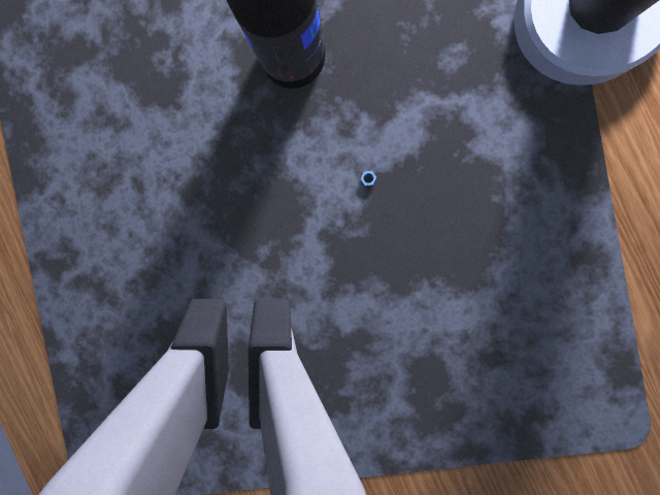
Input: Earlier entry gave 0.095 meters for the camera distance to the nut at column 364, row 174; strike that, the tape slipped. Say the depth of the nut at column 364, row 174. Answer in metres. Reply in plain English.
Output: Roughly 0.306 meters from the viewpoint.
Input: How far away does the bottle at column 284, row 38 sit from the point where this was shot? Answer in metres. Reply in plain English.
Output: Close to 0.23 meters.
